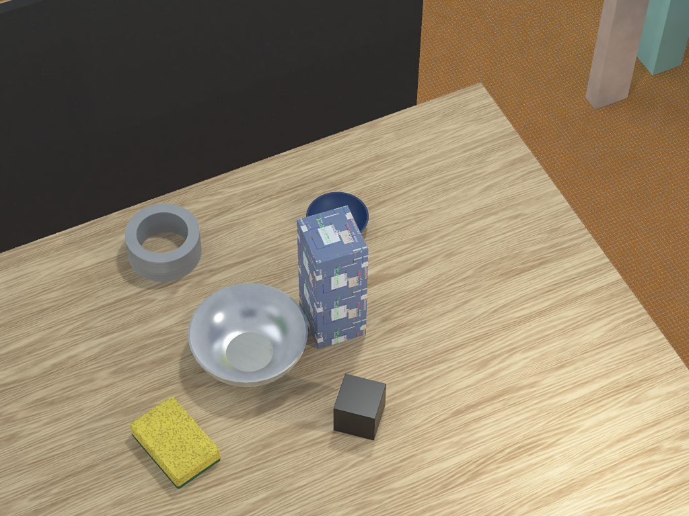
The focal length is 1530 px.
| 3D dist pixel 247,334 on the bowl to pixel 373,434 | 0.8ft |
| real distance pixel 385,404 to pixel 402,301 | 0.6ft |
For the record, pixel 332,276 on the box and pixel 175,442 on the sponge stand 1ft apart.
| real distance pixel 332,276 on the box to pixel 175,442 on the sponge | 1ft |
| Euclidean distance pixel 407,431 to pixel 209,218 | 1.5ft |
